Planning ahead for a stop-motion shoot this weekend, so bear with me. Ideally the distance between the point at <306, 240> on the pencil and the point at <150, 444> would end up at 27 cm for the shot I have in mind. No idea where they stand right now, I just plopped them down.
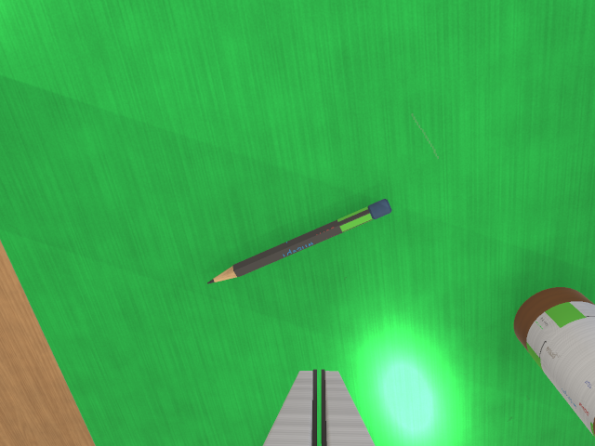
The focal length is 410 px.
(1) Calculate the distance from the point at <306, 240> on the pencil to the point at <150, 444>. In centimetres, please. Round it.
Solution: 19
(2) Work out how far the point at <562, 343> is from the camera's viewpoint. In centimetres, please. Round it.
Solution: 20
